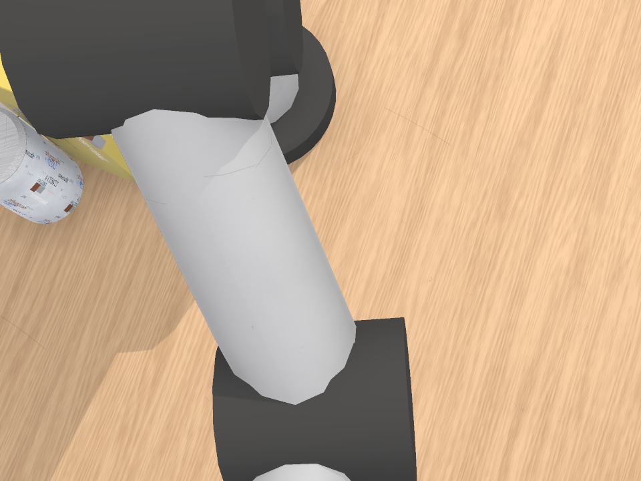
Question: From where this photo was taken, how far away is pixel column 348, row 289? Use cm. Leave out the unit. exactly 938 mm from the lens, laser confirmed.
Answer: 93.8

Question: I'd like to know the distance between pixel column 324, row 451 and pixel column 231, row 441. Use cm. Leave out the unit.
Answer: 6.7

